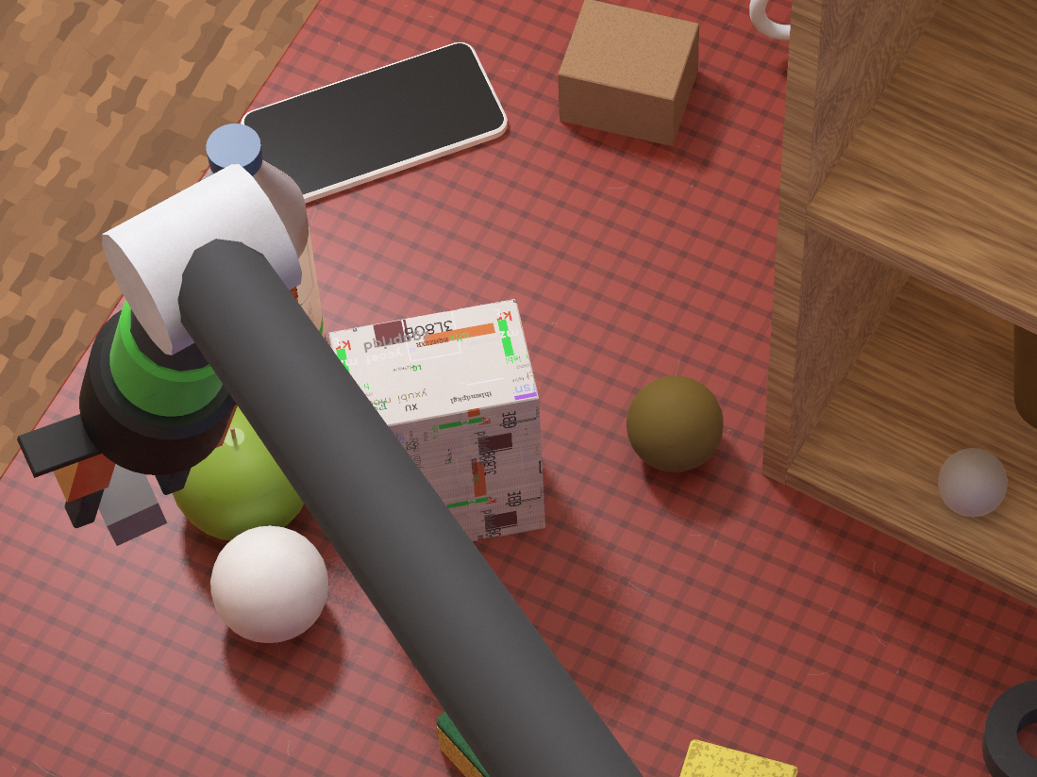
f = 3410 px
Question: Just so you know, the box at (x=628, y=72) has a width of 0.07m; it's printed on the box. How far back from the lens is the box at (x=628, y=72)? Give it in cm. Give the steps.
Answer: Physical size ≈ 7.0 cm (your figure)
Opposite edges: (564, 57), (691, 86)
Apparent size = √((691 - 564)² + (86 - 57)²) = 130 px
Depth = focal length · physical size / apparent size = 3410 · 7.0 / 130 = 183.6 cm
